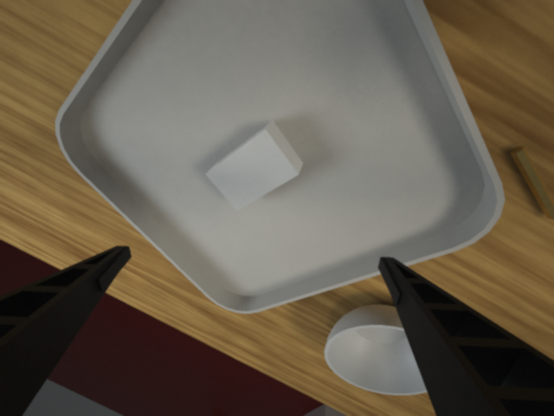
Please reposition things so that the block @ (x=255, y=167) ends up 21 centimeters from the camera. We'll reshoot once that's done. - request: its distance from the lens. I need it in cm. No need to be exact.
19 centimeters
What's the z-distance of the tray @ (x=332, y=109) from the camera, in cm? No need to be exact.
17 centimeters
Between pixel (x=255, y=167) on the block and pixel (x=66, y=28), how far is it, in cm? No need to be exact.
16 centimeters
